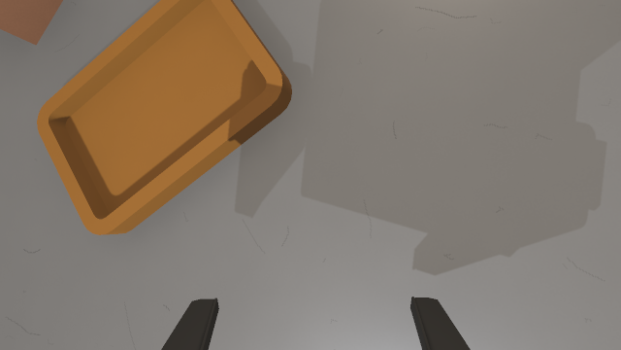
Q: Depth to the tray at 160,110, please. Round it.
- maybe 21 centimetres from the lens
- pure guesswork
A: 18 centimetres
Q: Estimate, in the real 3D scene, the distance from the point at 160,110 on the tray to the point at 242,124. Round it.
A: 5 centimetres
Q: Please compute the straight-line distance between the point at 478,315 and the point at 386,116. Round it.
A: 8 centimetres
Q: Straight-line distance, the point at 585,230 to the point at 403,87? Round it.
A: 8 centimetres
